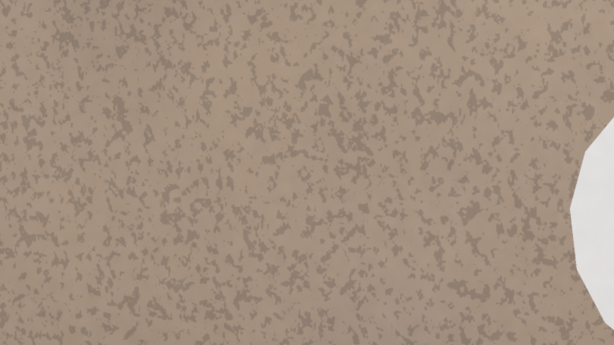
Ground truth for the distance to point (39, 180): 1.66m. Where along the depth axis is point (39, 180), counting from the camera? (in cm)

166

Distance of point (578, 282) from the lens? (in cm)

148.1

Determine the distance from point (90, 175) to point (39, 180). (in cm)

3.3

